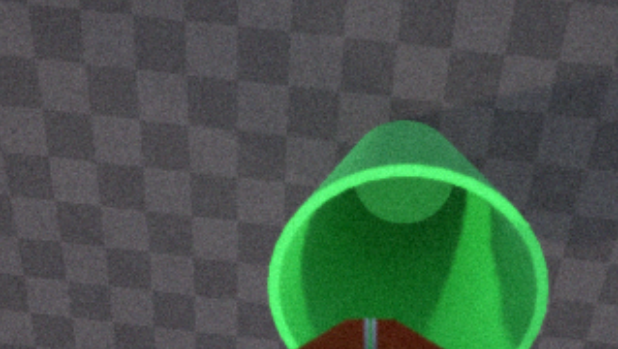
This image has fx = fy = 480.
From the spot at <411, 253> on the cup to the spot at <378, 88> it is 78 mm.
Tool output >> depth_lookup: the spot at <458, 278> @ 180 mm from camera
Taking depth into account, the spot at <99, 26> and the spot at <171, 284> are 136 mm apart.
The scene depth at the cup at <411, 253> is 213 mm.
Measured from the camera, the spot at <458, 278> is 180 mm away.
